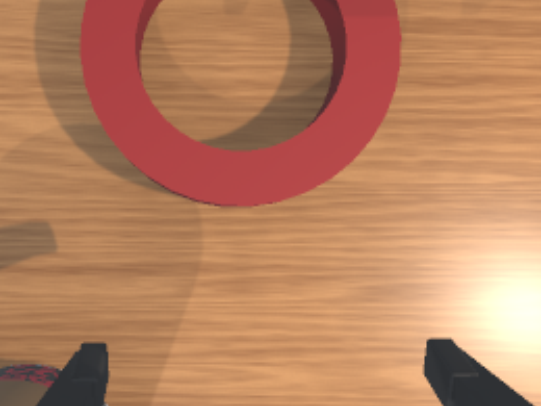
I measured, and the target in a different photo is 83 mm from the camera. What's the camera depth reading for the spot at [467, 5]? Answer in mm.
About 277 mm
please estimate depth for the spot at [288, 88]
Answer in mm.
About 267 mm
